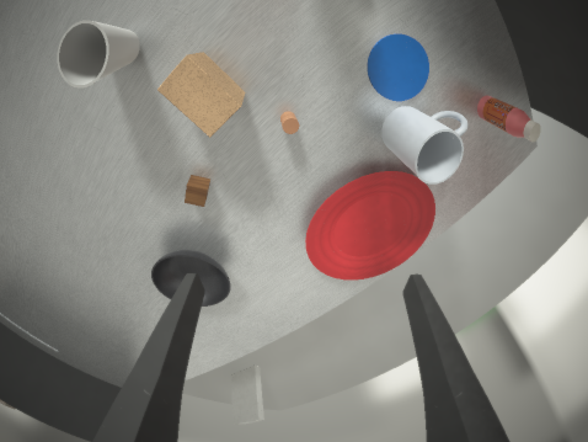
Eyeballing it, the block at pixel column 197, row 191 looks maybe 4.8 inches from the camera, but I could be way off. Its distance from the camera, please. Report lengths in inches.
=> 13.6 inches.
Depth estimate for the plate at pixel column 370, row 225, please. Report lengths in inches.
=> 18.1 inches.
